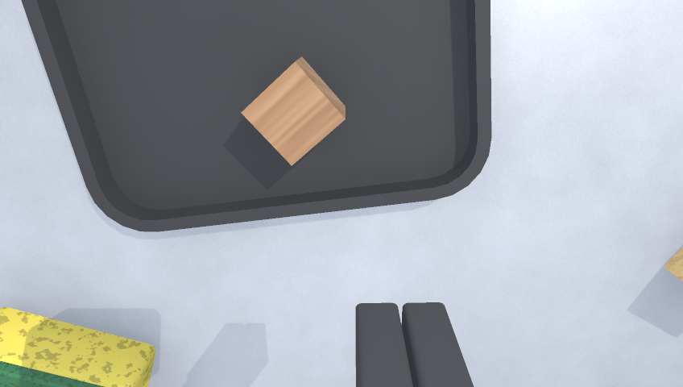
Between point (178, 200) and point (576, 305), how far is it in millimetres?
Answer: About 187 mm.
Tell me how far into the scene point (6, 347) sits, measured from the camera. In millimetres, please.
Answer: About 190 mm.
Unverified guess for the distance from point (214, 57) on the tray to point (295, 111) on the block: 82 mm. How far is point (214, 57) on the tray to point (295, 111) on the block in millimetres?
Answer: About 44 mm.
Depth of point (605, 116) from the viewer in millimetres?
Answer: About 179 mm.
